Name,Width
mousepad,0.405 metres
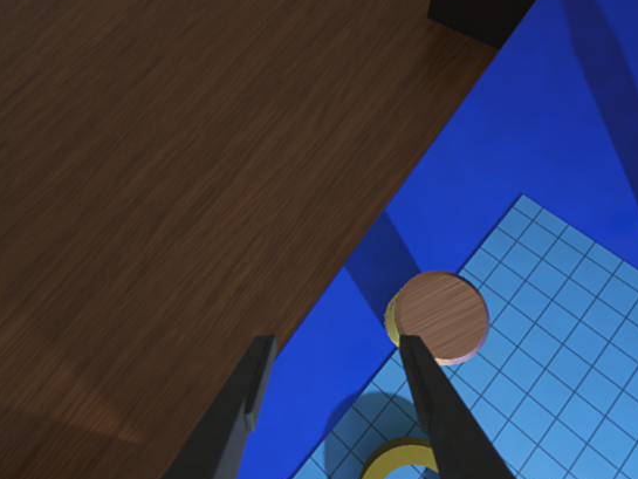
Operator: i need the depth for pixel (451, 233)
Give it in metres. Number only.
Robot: 0.353
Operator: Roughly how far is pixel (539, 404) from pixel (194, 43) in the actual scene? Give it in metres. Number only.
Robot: 1.904
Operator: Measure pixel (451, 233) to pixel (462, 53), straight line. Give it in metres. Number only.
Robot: 1.393
